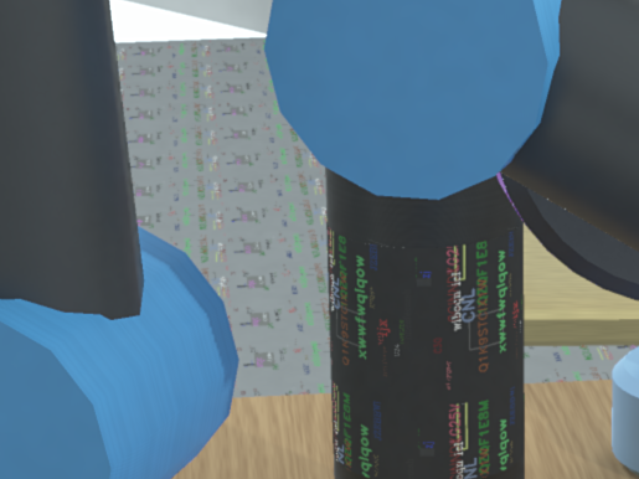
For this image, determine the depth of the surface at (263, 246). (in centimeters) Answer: 377.8 cm
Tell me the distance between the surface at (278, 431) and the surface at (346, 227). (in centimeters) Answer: 18.4 cm
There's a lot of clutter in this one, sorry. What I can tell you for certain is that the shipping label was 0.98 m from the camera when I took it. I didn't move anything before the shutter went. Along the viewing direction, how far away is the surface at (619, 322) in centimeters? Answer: 205.1 cm
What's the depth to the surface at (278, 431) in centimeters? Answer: 95.6 cm
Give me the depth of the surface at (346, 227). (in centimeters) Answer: 78.9 cm
